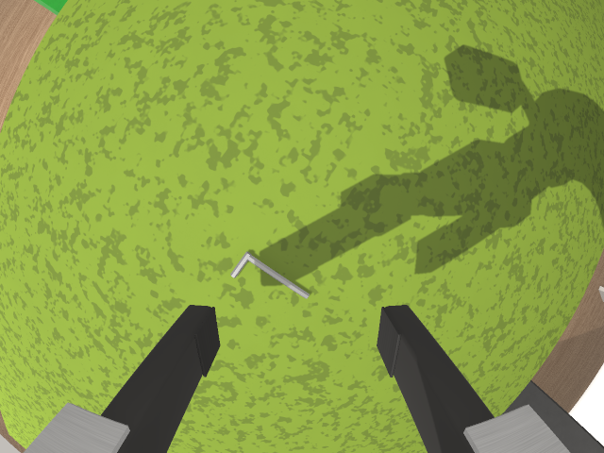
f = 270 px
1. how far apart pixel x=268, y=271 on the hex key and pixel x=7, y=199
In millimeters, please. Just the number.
249
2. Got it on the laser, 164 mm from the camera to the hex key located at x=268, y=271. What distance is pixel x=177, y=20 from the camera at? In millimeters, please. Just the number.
132
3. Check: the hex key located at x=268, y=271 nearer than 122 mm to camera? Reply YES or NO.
NO
